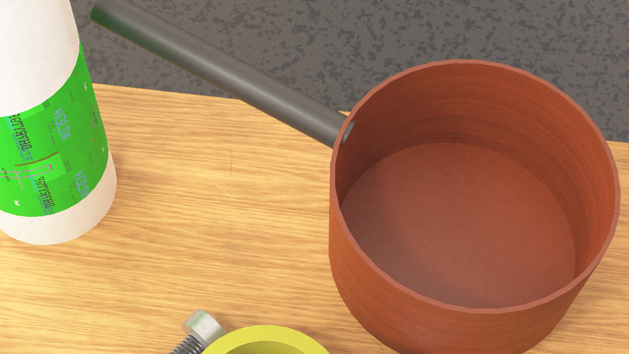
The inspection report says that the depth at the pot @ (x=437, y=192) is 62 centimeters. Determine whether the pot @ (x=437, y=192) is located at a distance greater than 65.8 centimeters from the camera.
no
